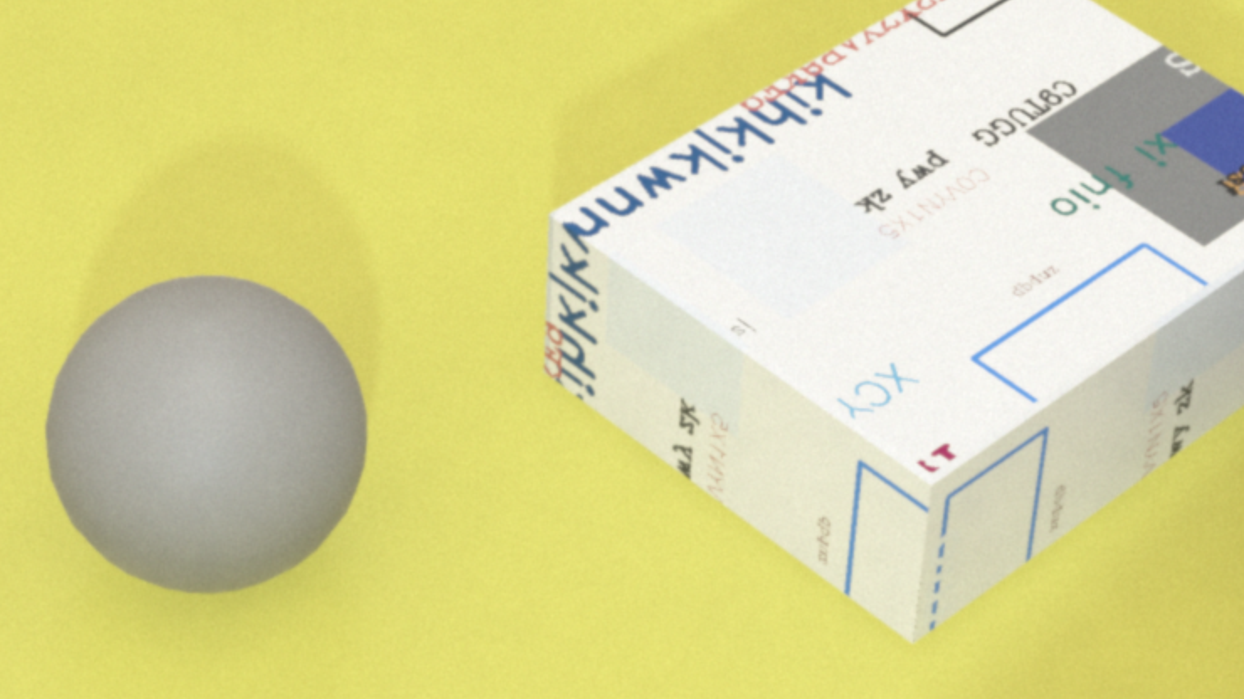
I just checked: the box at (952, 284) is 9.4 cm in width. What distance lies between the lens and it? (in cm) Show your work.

Actual size ≈ 9.4 cm (from the question)
Edges: (676, 468), (1217, 79)
Size in the image = √((1217 - 676)² + (468 - 79)²) = 666 px
Focal length ≈ 4080 px
Distance = focal length · actual size / size in the image = 4080 · 9.4 / 666 = 57.6 cm
